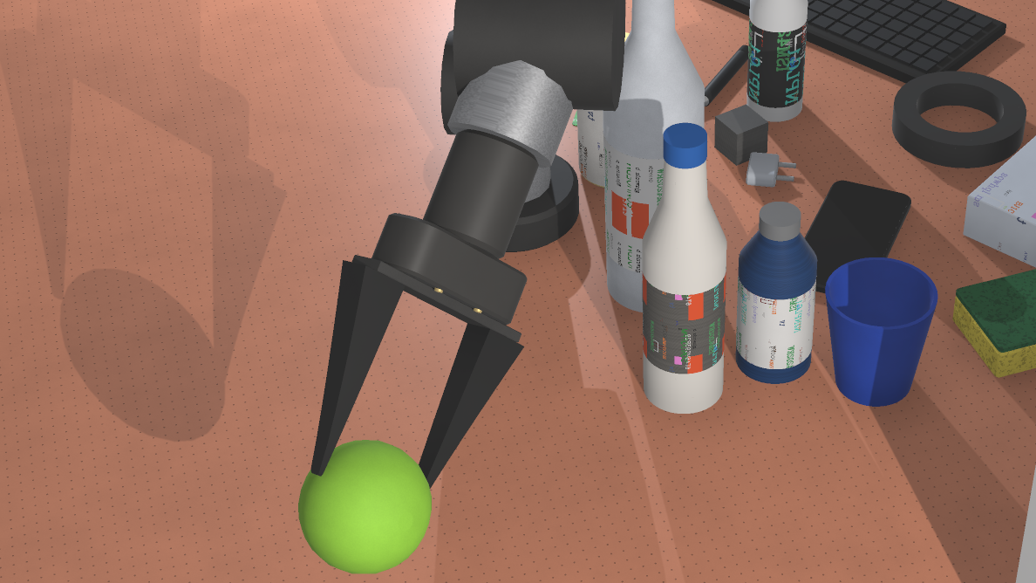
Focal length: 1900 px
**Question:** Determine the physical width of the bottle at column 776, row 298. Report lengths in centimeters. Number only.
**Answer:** 6

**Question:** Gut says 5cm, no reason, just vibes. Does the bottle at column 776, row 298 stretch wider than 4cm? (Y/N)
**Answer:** Y

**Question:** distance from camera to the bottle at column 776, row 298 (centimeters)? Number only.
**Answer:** 138

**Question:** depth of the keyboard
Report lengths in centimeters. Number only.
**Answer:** 182

